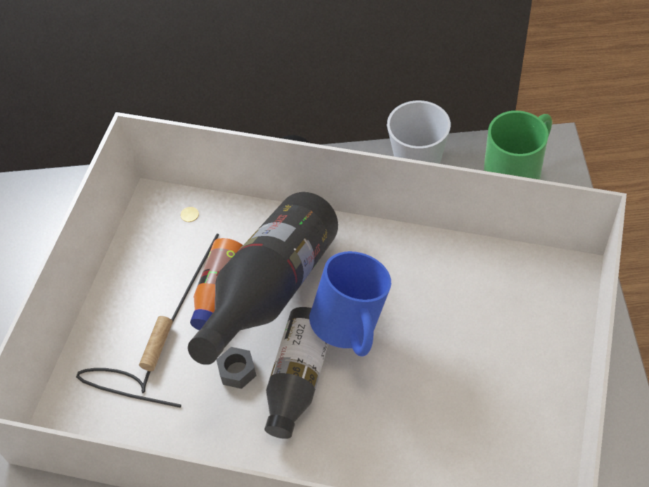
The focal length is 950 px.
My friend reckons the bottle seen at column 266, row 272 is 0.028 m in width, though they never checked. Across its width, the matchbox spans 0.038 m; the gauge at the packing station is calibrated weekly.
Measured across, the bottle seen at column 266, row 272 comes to 0.073 m.
